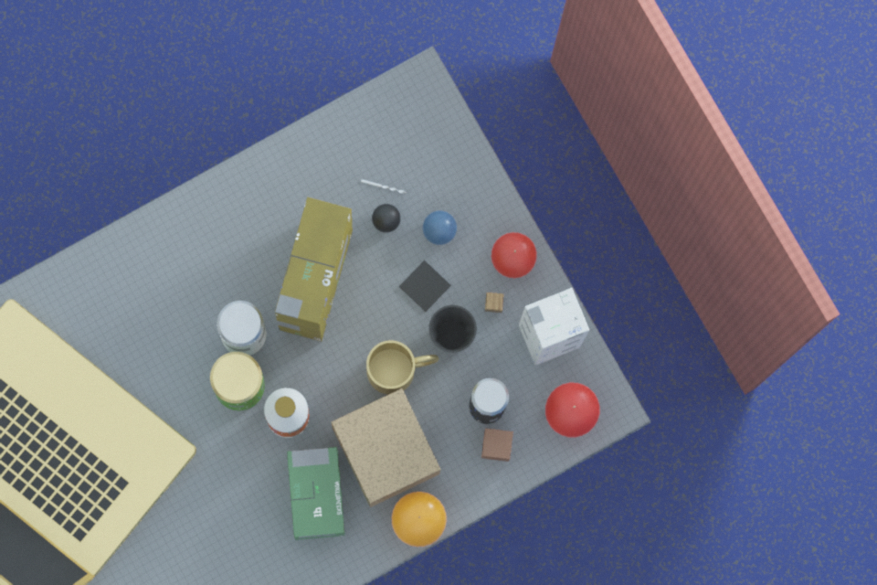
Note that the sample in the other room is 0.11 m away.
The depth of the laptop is 4.29 m.
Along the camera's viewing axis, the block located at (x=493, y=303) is 4.32 m out.
